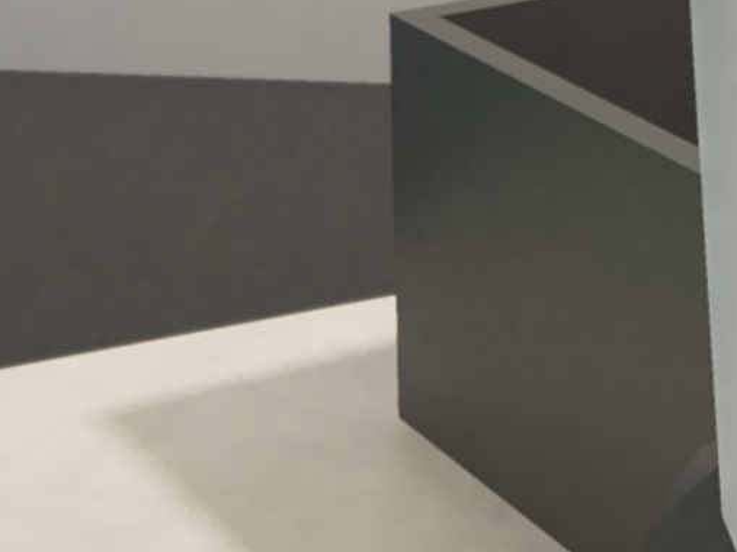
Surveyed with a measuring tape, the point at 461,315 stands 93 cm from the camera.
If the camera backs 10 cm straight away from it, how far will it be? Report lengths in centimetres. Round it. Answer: 103 cm.
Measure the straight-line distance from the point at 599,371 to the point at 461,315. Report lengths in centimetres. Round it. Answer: Around 10 cm.
